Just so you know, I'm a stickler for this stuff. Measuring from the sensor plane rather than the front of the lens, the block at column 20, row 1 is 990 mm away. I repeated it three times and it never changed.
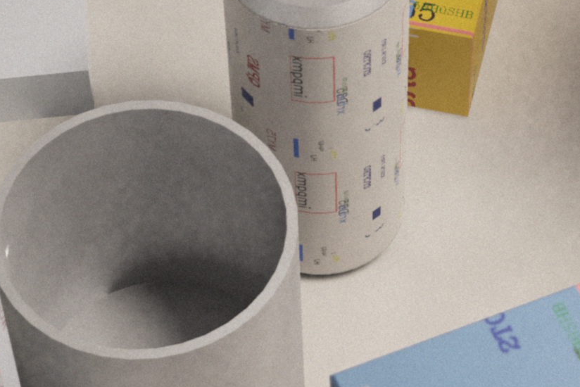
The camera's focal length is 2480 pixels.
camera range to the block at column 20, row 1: 990 mm
